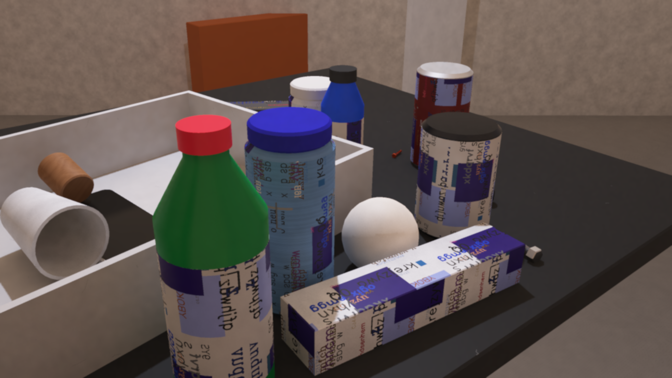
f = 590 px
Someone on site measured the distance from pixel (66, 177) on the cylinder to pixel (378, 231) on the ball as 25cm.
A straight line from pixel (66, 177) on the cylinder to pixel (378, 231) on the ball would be 25cm long.
